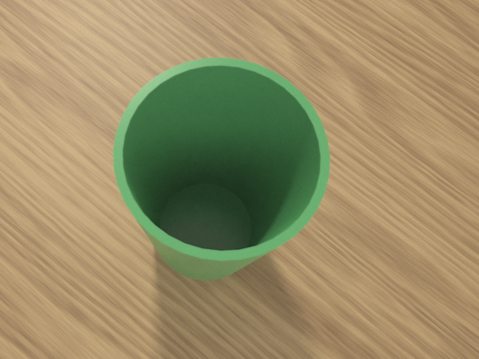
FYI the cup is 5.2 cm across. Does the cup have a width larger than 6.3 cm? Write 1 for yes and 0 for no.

0

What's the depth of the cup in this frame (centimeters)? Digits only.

21

